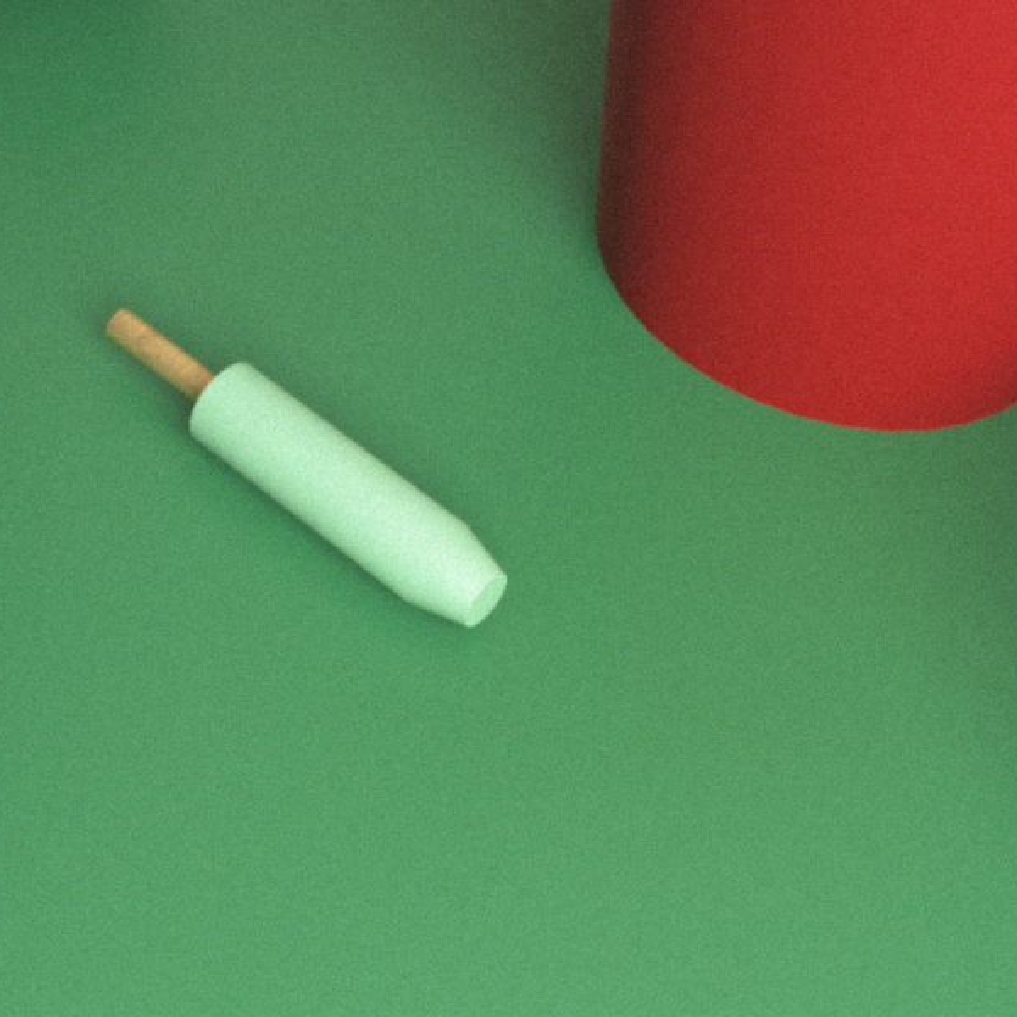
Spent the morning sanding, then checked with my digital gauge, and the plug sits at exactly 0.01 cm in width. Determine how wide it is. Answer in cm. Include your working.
0.01 cm can't be right, so I'll go by the picture.
Depth: about 24.5 cm
Edge pixels: (273, 499), (329, 424)
Span in the image = sqrt((329 - 273)^2 + (499 - 424)^2) = 94 px
Focal length: about 2200 px
Actual span = depth * span in the image / focal length = 24.5 * 94 / 2200 = 1.0 cm
